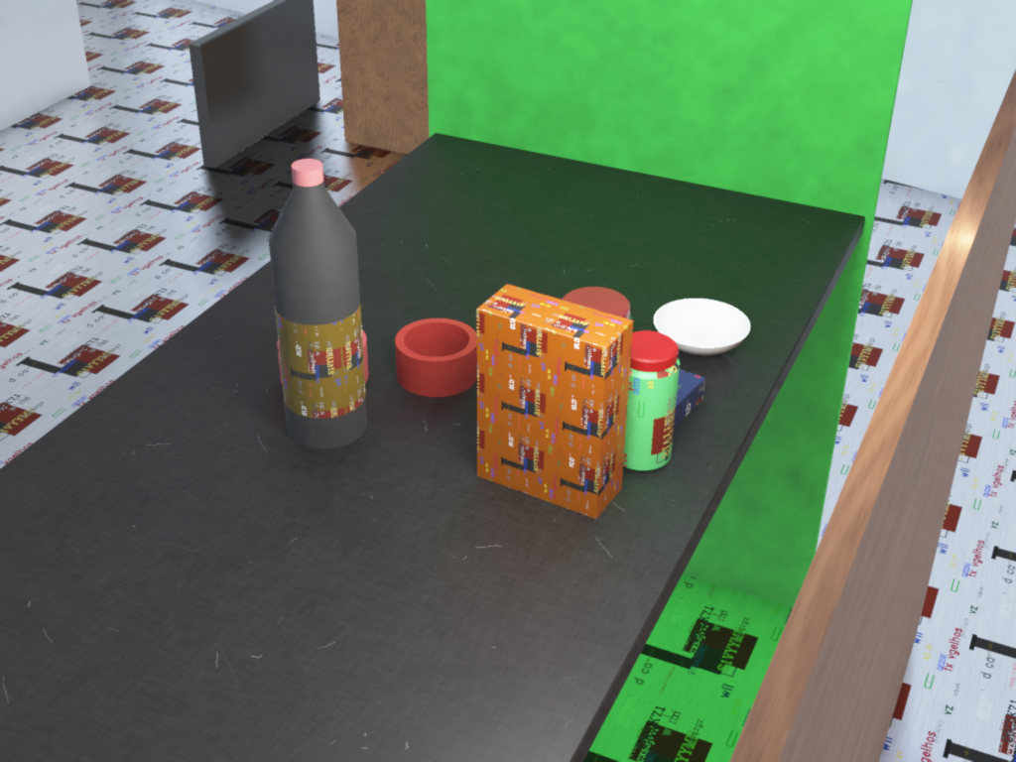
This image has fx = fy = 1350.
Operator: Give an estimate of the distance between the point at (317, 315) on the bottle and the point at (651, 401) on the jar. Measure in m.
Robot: about 0.35 meters
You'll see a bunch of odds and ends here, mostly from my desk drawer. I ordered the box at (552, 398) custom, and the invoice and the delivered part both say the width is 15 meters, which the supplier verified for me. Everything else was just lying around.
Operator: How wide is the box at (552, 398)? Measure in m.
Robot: About 0.15 meters, going by the photo. Is 15 meters a typo?
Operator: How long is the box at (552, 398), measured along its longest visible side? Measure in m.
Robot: about 0.21 meters
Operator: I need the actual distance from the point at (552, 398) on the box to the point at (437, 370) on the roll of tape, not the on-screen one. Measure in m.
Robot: about 0.25 meters
